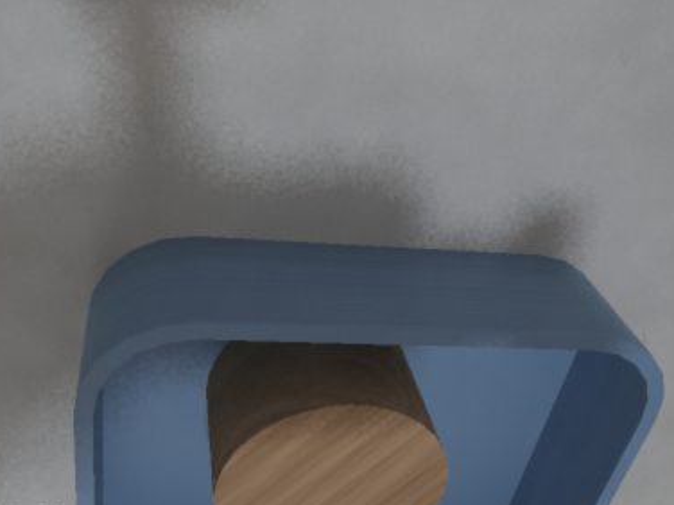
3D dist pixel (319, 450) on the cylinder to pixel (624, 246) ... 11.4cm
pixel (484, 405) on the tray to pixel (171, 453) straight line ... 10.6cm
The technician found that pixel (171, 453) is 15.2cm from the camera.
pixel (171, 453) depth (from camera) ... 15.2cm
